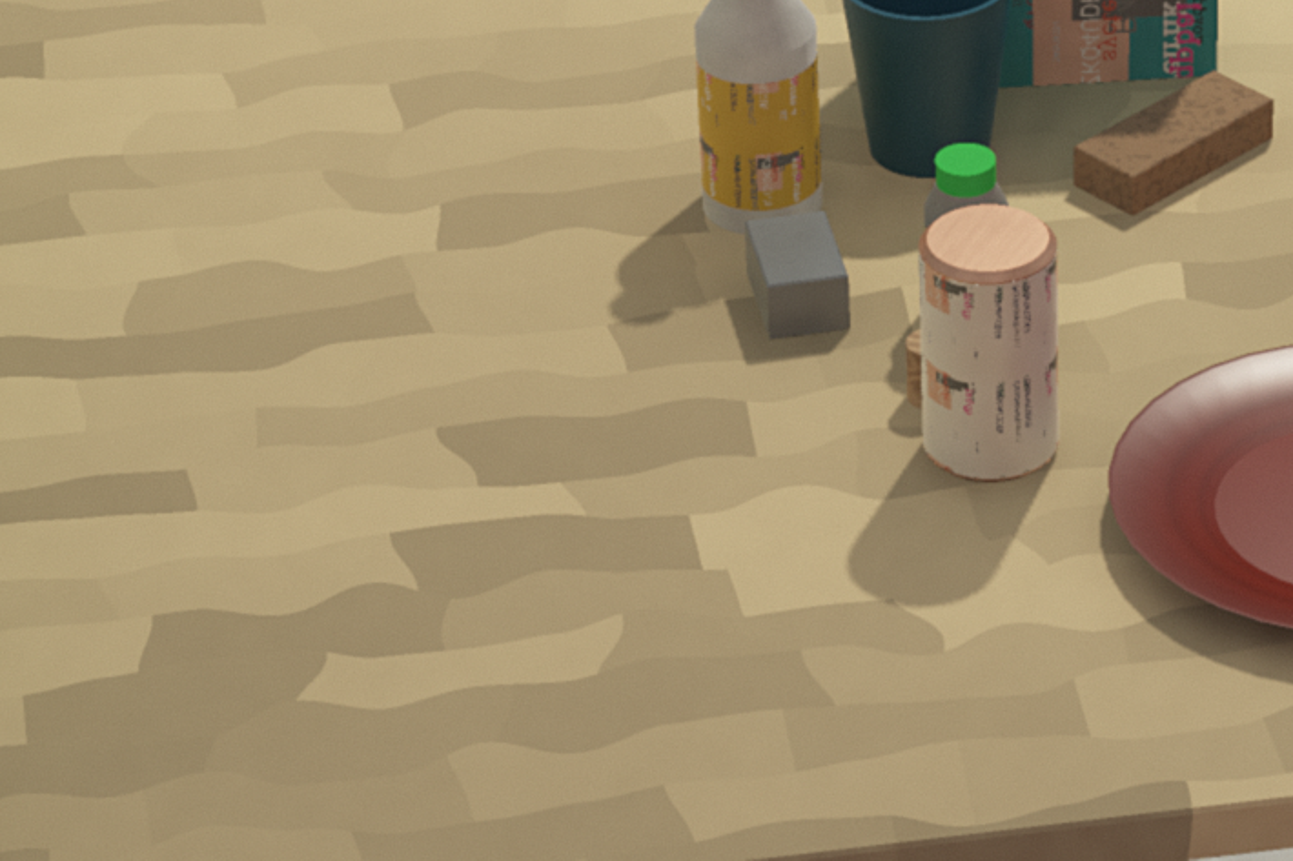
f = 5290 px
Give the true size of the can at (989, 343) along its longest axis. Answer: 0.4 ft.
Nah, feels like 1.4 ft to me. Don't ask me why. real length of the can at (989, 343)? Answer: 0.4 ft.
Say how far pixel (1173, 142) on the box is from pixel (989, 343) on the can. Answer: 1 ft.
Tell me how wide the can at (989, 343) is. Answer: 0.2 ft.
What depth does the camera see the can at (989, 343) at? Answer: 8.2 ft.
